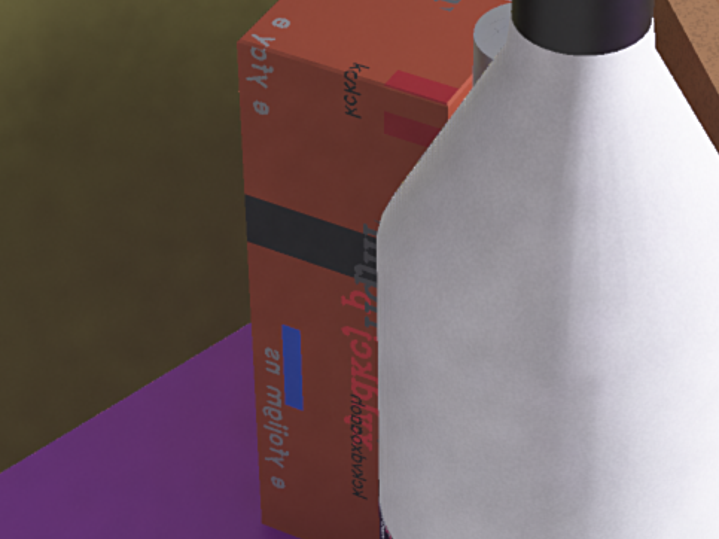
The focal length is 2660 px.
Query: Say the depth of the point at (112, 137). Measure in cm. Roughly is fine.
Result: about 111 cm
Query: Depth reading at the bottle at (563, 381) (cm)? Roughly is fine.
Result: about 57 cm
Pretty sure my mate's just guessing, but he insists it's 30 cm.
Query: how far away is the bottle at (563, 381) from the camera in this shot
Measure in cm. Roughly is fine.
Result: about 57 cm
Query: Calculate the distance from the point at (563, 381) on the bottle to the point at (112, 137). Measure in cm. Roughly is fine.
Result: about 57 cm
